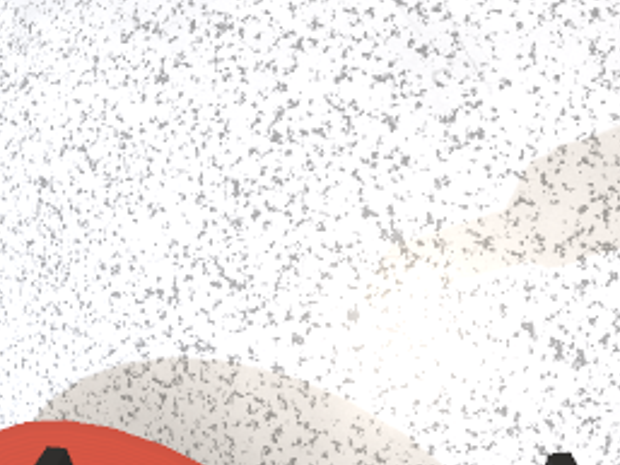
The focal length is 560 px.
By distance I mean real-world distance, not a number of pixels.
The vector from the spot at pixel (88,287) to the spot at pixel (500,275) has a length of 11.5 centimetres.
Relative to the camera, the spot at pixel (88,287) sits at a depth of 15.8 centimetres.
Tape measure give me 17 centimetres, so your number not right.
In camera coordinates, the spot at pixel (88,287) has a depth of 17 centimetres.
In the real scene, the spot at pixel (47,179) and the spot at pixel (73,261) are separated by 3 centimetres, point to point.
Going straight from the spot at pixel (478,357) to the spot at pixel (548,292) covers 2.5 centimetres.
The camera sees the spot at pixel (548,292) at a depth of 13.5 centimetres.
